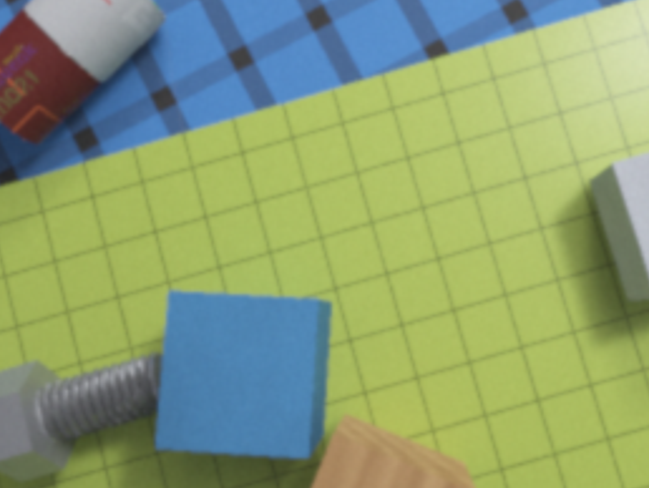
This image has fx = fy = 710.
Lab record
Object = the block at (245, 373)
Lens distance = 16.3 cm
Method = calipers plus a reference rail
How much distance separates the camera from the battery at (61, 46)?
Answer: The range from the camera to the battery at (61, 46) is 18.7 cm.
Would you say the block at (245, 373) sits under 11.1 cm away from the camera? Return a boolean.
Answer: false
